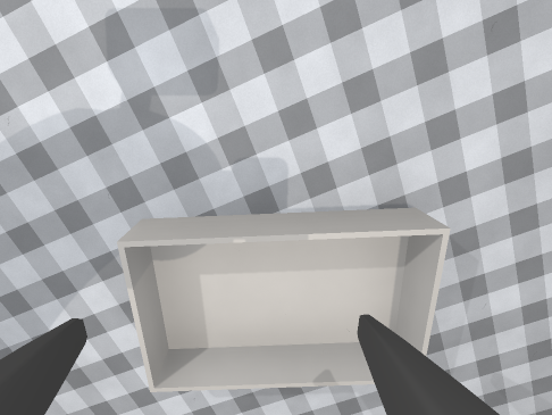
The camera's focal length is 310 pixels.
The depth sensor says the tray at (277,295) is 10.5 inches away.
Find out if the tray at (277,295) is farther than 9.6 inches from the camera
Yes
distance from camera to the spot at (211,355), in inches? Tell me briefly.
The depth of the spot at (211,355) is 10.6 inches.
